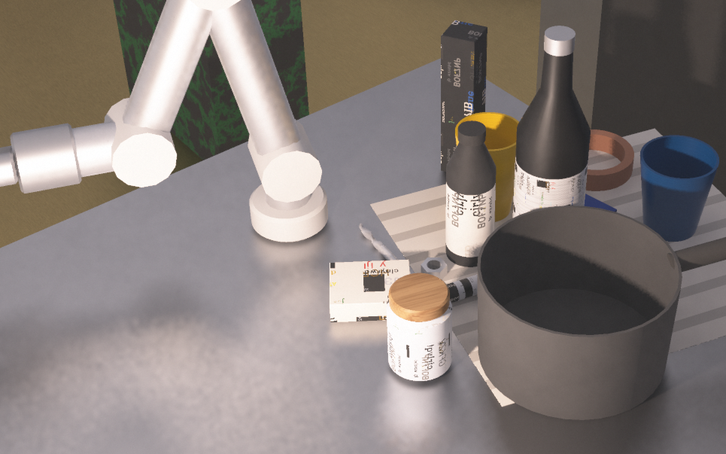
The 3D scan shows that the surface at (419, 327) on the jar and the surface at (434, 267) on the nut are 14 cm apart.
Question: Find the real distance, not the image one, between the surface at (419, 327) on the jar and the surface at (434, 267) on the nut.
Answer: 14 cm

